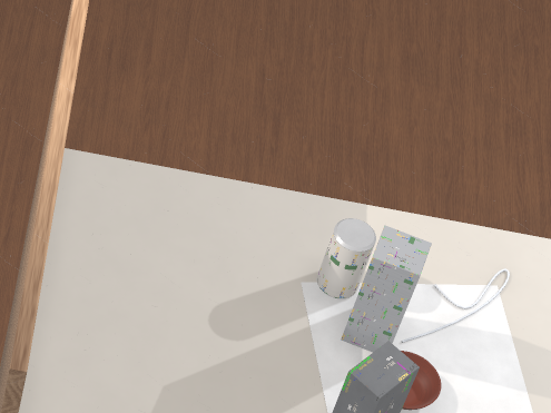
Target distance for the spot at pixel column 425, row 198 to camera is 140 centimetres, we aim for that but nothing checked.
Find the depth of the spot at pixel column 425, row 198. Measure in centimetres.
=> 455 centimetres.
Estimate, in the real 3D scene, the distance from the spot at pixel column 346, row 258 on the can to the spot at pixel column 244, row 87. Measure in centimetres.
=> 152 centimetres.
